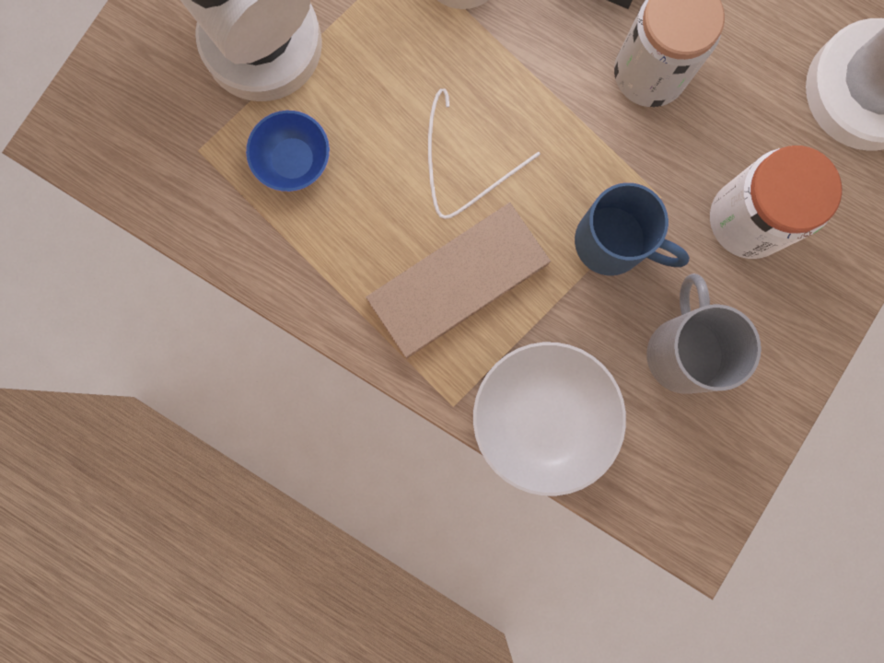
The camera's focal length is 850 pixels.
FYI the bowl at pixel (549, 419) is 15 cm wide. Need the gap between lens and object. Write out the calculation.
Physical span ≈ 15.0 cm (your figure)
Endpoints: (473, 418), (625, 418)
Span in the image = 625 - 473 = 152 px
Distance from the camera = focal length × physical span / span in the image = 850 × 15.0 / 152 = 83.9 cm
